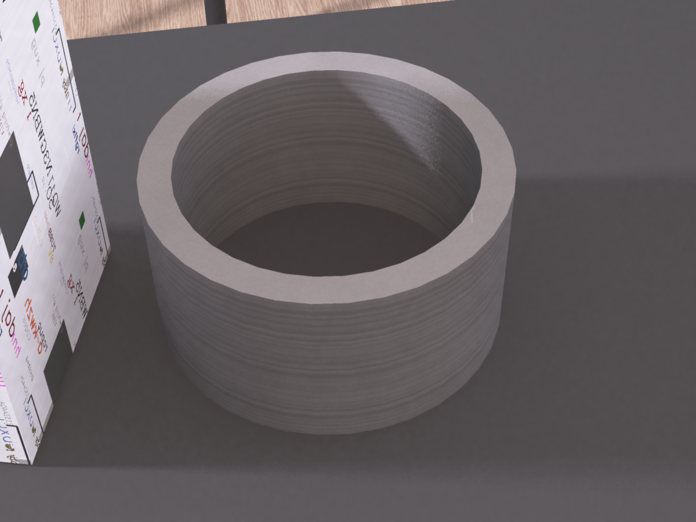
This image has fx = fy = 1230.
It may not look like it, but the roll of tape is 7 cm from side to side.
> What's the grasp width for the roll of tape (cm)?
According to the information above, 7cm.
